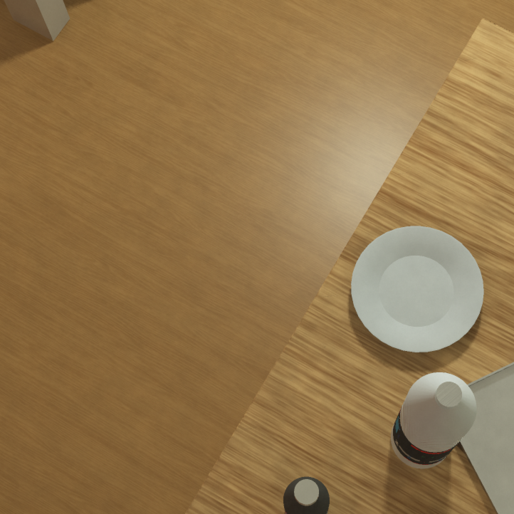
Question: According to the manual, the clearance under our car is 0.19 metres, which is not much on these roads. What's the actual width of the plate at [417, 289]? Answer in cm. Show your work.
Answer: Depth ≈ 157.6 cm
Edge pixels: (359, 257), (475, 320)
Size in pixels = √((475 - 359)² + (320 - 257)²) = 132 px
Focal length ≈ 1060 px
Actual size = depth · size in pixels / focal length = 157.6 · 132 / 1060 = 19.6 cm
